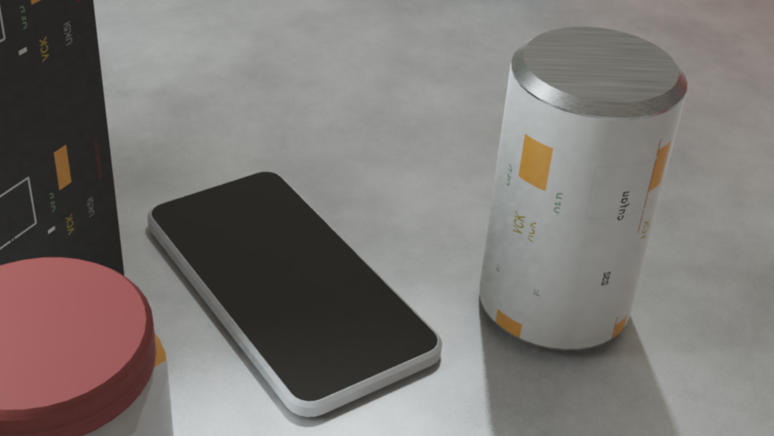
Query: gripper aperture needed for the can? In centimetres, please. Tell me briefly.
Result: Maybe 6.4 centimeters.
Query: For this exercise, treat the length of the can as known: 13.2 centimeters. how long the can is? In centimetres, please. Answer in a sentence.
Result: It's 13.2 centimeters long.
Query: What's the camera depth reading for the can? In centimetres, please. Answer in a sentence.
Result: The depth is 40.2 centimeters.
